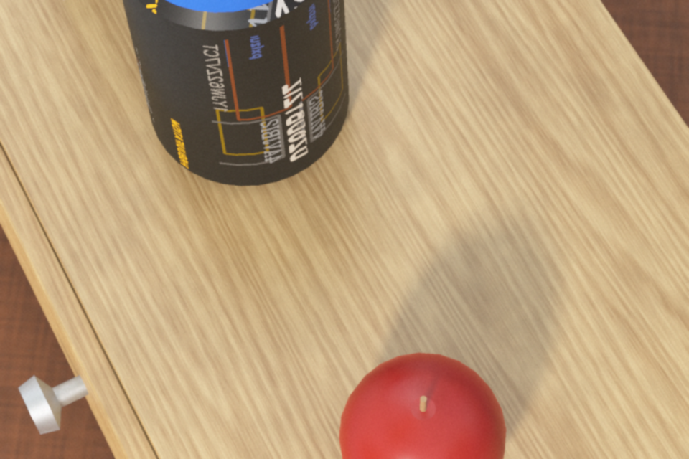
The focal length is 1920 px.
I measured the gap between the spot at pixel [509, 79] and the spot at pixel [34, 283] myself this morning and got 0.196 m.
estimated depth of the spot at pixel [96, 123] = 0.663 m
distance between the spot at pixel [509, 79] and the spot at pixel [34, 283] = 0.196 m
